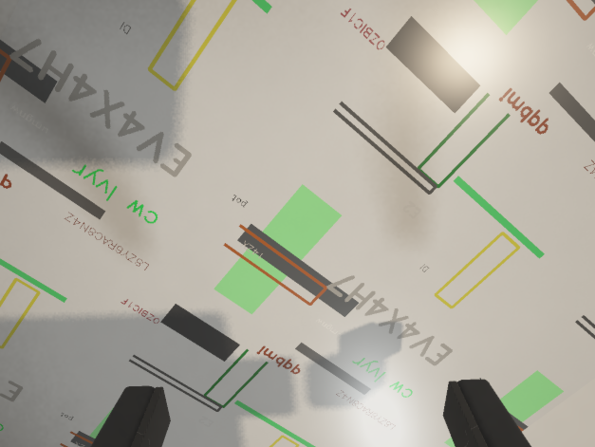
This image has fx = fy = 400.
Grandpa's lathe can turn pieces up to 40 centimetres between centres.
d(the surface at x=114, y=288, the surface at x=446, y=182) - 10.8 centimetres
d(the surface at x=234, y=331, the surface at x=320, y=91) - 8.1 centimetres
